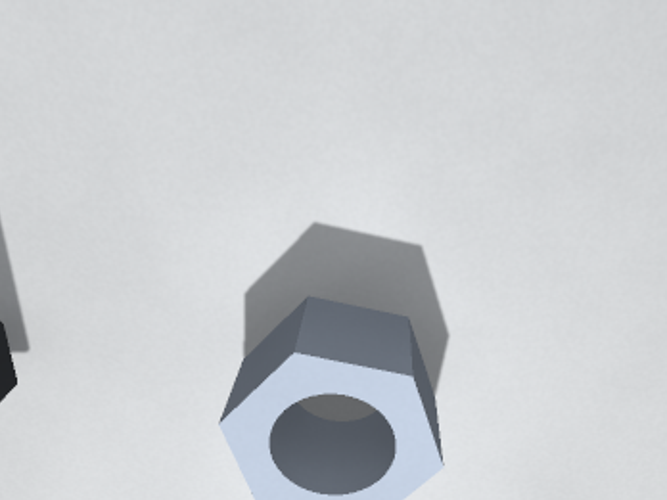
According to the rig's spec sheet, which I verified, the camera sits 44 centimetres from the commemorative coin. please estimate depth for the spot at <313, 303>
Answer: The spot at <313, 303> has a depth from the camera of 8.3 centimetres.
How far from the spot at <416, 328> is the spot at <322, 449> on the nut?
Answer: Taking depth into account, the spot at <322, 449> on the nut and the spot at <416, 328> are 2.2 centimetres apart.
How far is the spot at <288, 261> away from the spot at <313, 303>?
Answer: A straight line from the spot at <288, 261> to the spot at <313, 303> would be 0.7 centimetres long.
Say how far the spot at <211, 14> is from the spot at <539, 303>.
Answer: Measured point to point, the spot at <211, 14> and the spot at <539, 303> are 5.9 centimetres apart.
